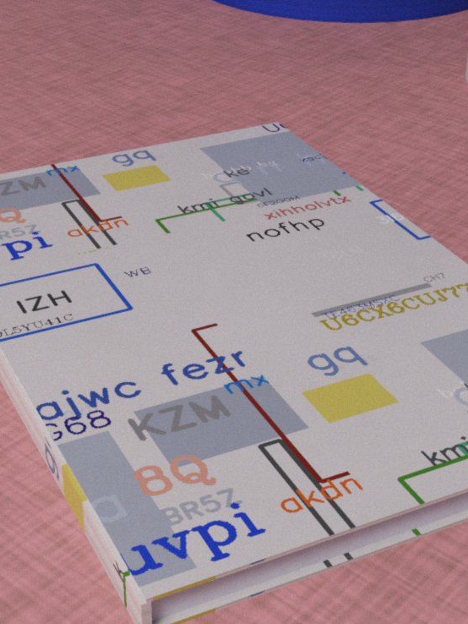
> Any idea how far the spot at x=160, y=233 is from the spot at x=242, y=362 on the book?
69 mm or so.
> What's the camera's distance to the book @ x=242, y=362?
Estimated at 279 mm.
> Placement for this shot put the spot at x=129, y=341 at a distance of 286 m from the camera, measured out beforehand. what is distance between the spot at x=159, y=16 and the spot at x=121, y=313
My estimate is 273 mm.
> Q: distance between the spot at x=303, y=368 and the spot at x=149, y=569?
It comes to 75 mm.
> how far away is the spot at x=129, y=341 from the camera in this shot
I think there's been a mix-up: it looks like 286 mm, not 286 m.
